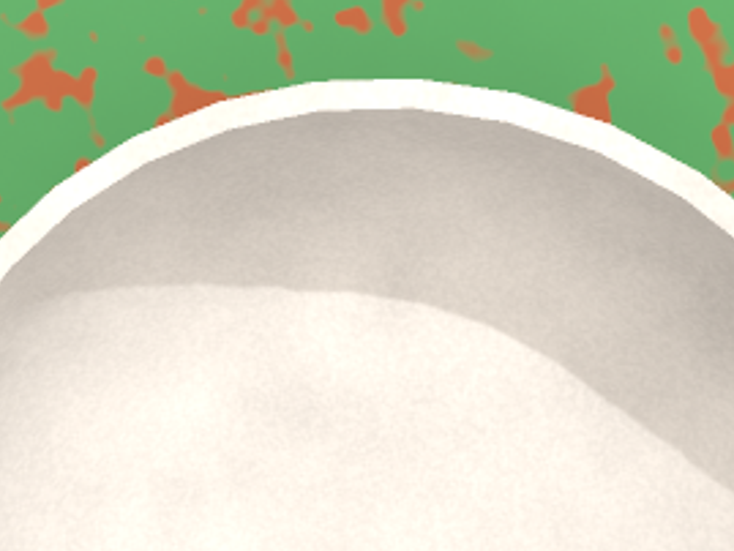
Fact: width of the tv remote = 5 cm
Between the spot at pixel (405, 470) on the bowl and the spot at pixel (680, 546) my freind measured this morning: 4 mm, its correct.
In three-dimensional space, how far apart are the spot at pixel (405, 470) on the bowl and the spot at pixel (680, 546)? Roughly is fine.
That 4 mm doesn't fit this picture. I'd estimate 4 cm.
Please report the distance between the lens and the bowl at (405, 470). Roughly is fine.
13 cm.
